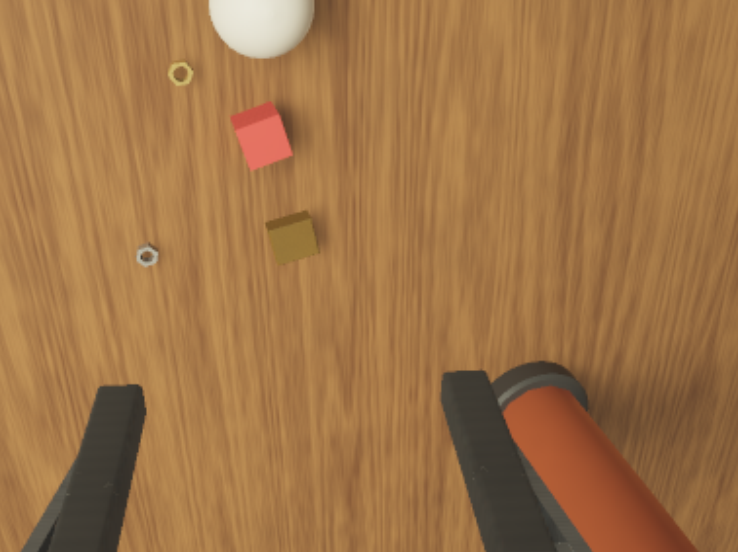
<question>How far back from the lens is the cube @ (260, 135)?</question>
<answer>Looks like 439 millimeters.</answer>
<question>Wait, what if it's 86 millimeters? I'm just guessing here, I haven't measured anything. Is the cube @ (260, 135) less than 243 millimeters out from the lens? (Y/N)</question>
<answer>N</answer>
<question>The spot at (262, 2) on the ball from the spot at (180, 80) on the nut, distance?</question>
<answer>It's about 83 millimeters.</answer>
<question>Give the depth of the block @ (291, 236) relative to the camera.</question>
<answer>Looks like 491 millimeters.</answer>
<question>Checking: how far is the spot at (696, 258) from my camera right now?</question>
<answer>I'd estimate 618 millimeters.</answer>
